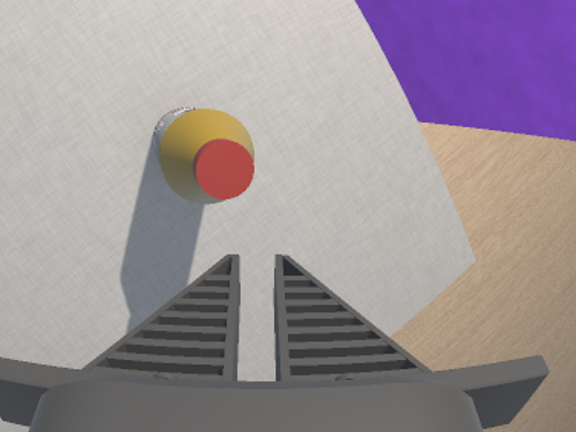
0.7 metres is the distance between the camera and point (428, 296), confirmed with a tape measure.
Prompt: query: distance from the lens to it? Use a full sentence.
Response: The distance from the camera to point (428, 296) is 0.7 metres.

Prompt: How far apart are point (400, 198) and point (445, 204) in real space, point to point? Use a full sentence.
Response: As the crow flies, point (400, 198) to point (445, 204) is 0.09 metres.

